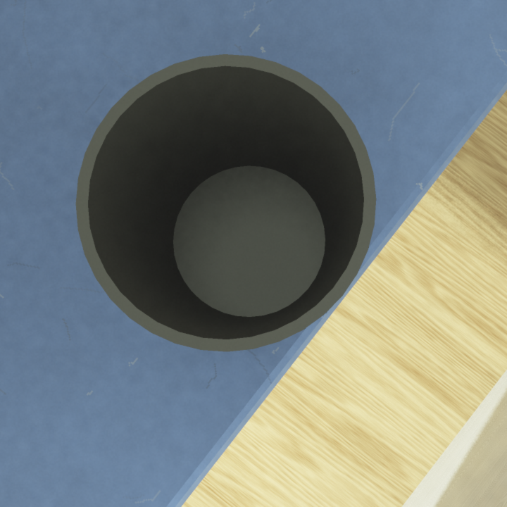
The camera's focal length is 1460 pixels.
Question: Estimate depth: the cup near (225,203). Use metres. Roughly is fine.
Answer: 0.44

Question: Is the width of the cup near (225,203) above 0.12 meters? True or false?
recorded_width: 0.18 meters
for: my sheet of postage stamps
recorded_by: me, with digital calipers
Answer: False.

